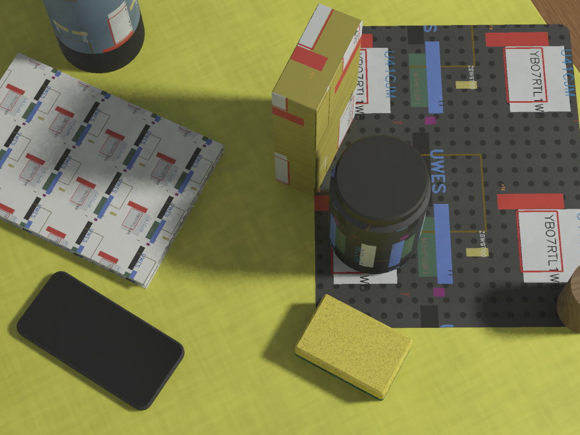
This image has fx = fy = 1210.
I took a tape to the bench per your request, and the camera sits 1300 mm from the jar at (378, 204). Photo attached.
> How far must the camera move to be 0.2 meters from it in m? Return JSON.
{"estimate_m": 1.1}
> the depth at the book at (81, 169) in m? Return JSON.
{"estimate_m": 1.488}
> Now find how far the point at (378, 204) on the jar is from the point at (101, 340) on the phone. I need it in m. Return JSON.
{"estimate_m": 0.369}
